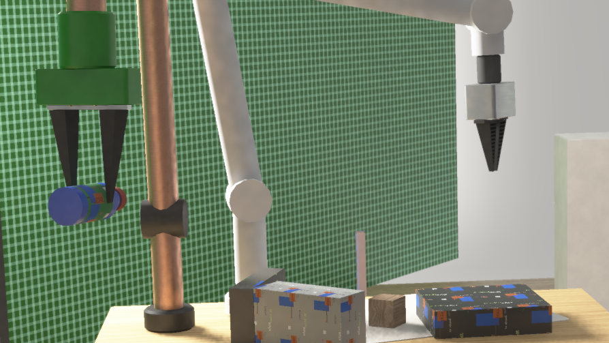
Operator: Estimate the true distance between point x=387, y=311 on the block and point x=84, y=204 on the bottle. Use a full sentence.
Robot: In the real scene, point x=387, y=311 on the block and point x=84, y=204 on the bottle are separated by 0.72 m, point to point.
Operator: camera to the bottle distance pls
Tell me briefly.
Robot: The bottle sits 1.75 m from the camera.
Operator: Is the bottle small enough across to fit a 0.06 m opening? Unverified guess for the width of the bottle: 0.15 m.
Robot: Yes
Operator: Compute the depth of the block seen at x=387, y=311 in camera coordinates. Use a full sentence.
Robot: Seen from the camera, the block seen at x=387, y=311 lies at a depth of 2.34 m.
